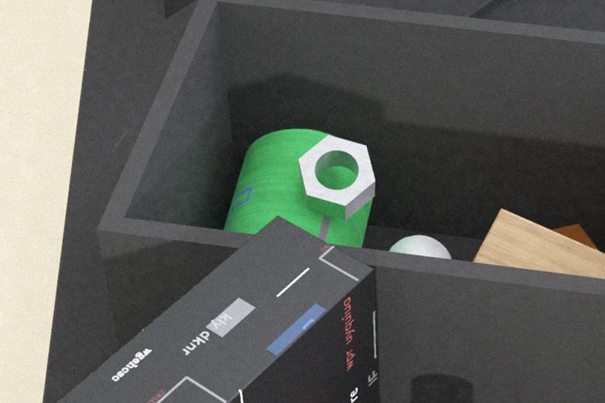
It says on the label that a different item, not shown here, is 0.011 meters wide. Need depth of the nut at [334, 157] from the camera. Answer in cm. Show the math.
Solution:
True span ~ 3.9 cm
Opposite edges: (303, 185), (371, 169)
Span in pixels = sqrt((371 - 303)**2 + (185 - 169)**2) = 70 px
Focal length ~ 1690 px
Distance from the camera = focal length * true span / span in pixels = 1690 * 3.9 / 70 = 94.2 cm
